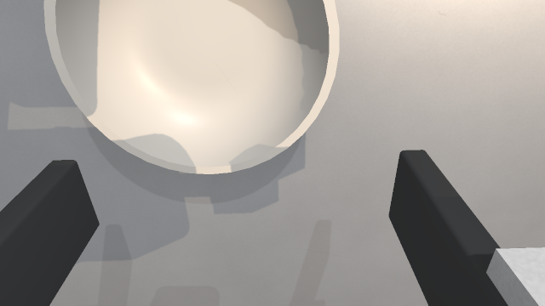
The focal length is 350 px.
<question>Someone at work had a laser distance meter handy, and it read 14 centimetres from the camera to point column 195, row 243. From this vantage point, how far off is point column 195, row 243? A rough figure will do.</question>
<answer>14 centimetres.</answer>
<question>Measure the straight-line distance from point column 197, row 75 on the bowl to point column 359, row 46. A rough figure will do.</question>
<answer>5 centimetres.</answer>
